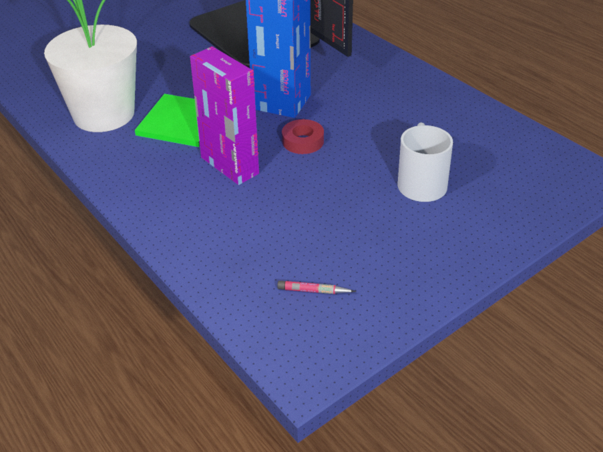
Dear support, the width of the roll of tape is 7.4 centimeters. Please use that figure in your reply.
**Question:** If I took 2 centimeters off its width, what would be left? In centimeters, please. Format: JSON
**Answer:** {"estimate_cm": 5.4}

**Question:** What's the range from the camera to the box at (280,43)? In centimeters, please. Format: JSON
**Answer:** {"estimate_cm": 144.9}

